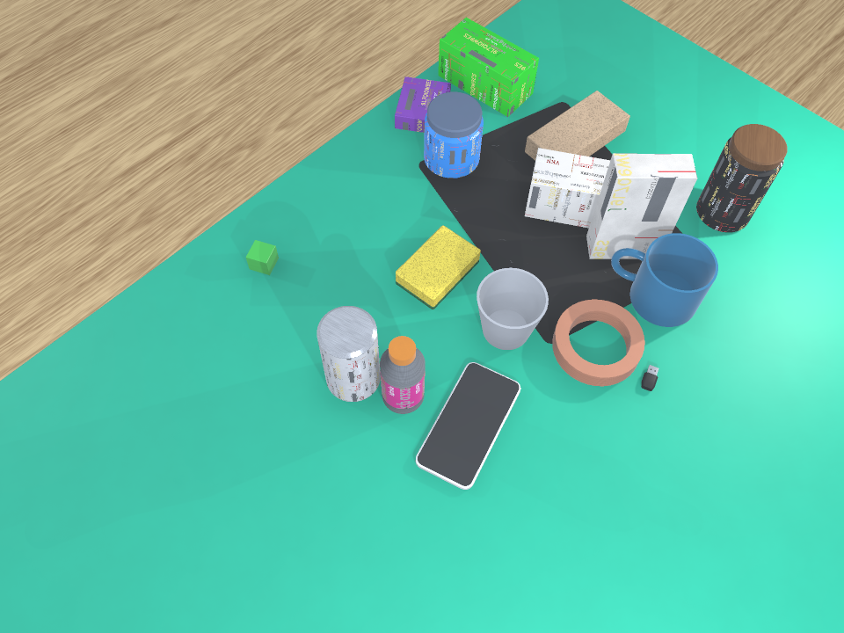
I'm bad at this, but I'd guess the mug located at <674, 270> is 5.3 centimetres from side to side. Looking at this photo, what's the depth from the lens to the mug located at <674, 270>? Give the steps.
Actual size ≈ 11.3 cm
Edge pixels: (630, 297), (713, 253)
Size in pixels = √((713 - 630)² + (297 - 253)²) = 94 px
Focal length ≈ 810 px
Distance = focal length × actual size / size in pixels = 810 × 11.3 / 94 = 97.4 cm
